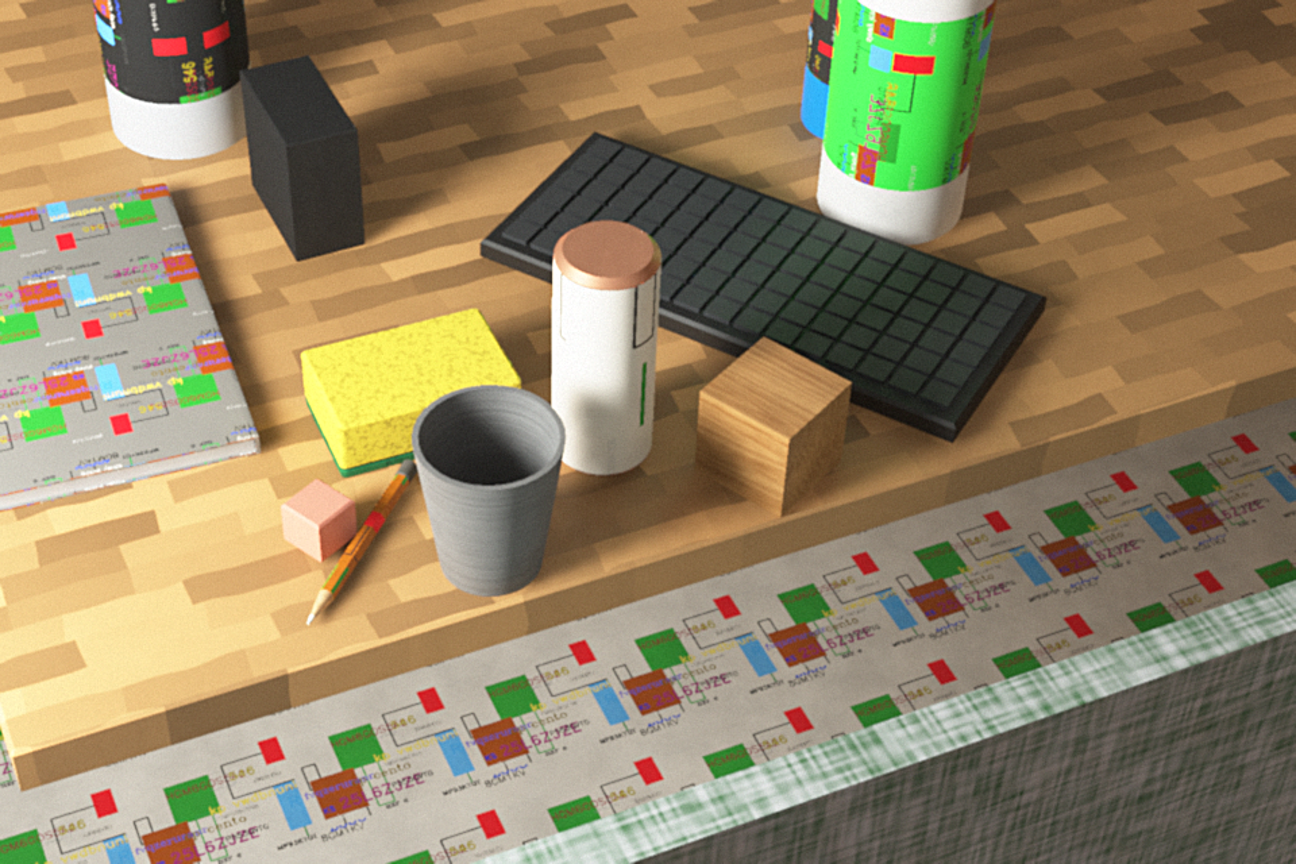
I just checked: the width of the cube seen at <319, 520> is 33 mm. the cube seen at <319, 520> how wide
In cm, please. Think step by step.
Actual size ≈ 3.3 cm, as given
So the width is 3.3 cm.
